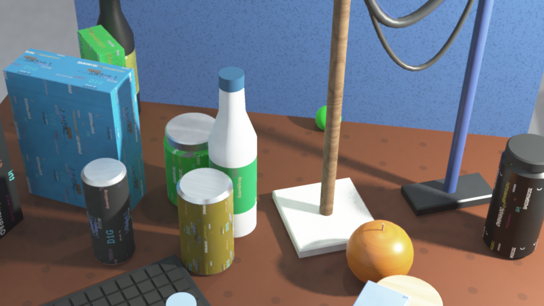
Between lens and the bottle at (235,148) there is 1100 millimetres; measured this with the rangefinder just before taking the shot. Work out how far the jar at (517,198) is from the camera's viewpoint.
1088 millimetres
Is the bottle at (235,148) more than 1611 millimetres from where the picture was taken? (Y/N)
N
